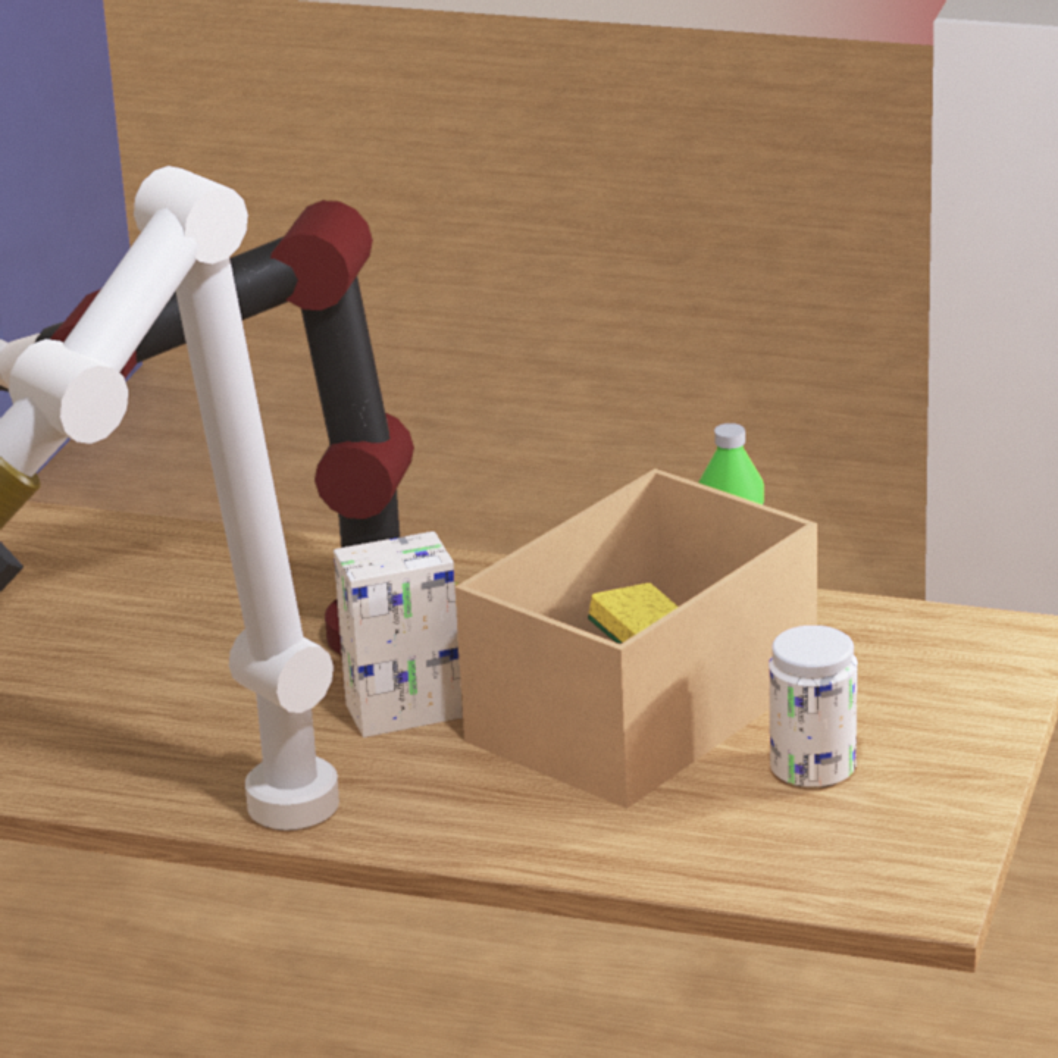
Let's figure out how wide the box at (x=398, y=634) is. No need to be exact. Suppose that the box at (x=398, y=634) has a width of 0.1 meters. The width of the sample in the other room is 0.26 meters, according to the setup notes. 0.1 meters wide.
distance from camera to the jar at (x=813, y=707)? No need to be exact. It's 2.8 meters away.
